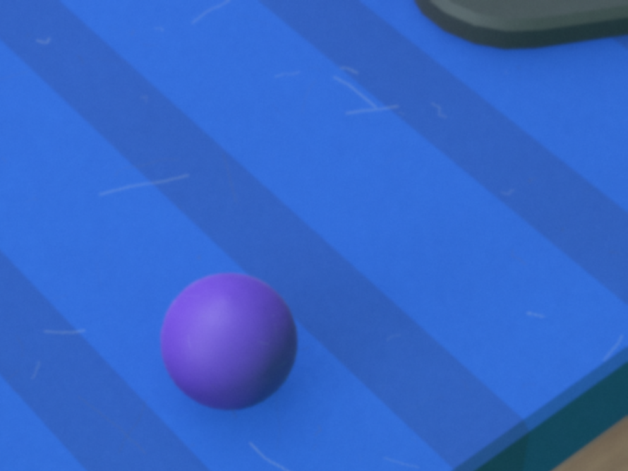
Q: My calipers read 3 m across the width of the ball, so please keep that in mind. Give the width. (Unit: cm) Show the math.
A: 3 m can't be right, so I'll go by the picture.
Depth ~ 38.4 cm
Endpoints: (160, 341), (297, 341)
Apparent span = 297 - 160 = 137 px
Focal length ~ 1920 px
Actual span = depth * apparent span / focal length = 38.4 * 137 / 1920 = 2.7 cm
